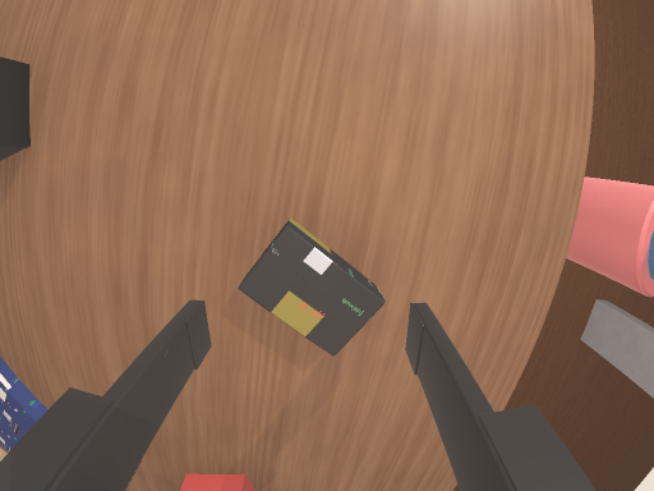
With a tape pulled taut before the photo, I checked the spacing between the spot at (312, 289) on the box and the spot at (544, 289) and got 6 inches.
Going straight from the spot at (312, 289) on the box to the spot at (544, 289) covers 6 inches.
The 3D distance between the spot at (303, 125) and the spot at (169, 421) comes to 9 inches.
